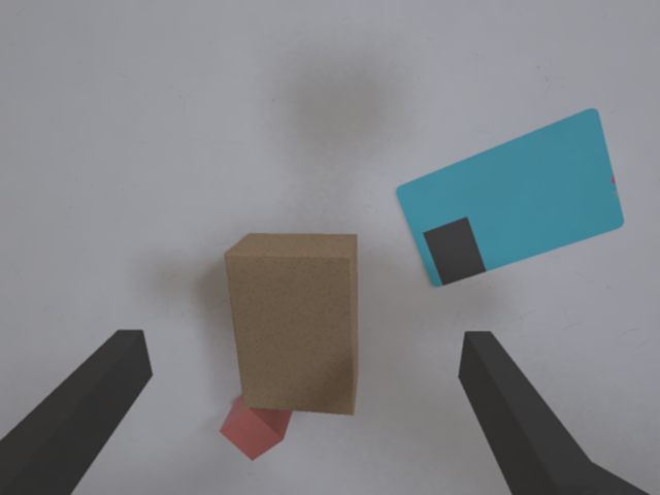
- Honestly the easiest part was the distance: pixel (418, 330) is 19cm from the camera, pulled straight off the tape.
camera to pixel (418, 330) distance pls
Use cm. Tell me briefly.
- That's 19cm.
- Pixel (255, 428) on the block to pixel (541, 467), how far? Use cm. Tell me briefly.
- It comes to 15.6cm.
